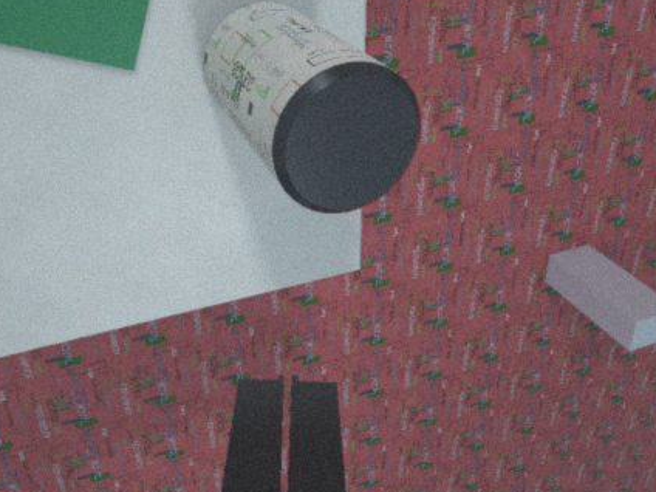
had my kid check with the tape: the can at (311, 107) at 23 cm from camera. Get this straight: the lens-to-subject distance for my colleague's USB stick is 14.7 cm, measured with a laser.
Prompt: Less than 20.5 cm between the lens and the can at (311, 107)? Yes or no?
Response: no

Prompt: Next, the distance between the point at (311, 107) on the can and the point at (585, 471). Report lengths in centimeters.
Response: ~201.4 cm

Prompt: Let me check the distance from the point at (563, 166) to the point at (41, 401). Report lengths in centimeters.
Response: ~105.9 cm

